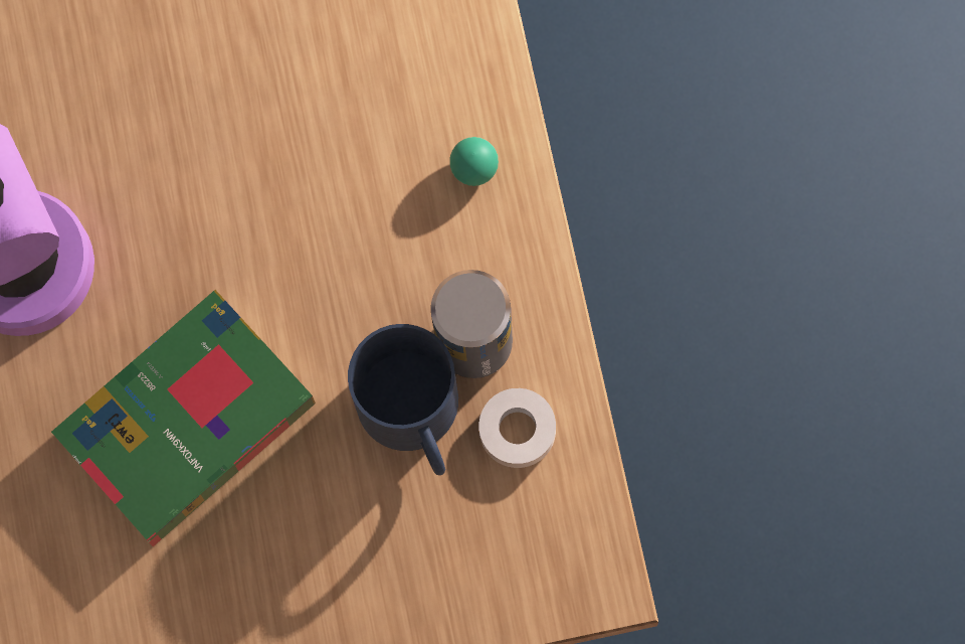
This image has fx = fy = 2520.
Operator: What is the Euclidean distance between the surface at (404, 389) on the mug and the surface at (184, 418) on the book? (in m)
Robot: 0.19 m.
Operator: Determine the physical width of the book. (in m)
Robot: 0.13 m.
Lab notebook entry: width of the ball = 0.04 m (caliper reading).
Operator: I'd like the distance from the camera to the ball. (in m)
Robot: 2.08 m.
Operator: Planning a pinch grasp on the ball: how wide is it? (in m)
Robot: 0.04 m.
